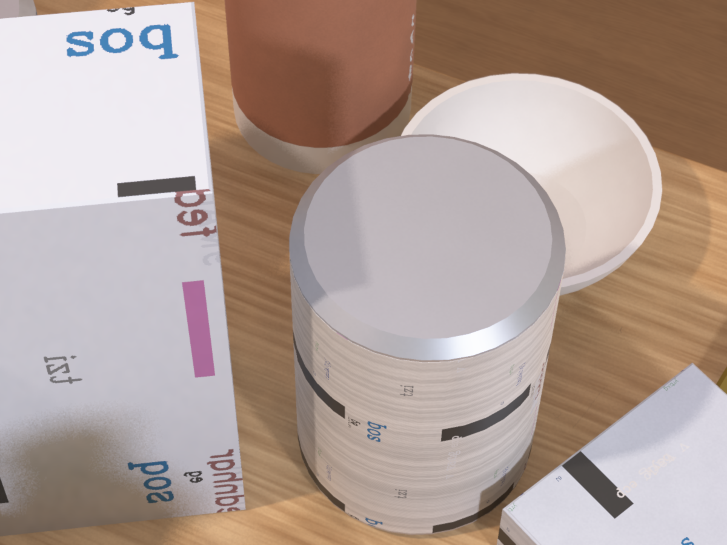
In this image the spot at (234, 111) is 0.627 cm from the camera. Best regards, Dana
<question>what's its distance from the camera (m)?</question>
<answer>0.627 cm can't be right. It looks like about 0.627 m.</answer>
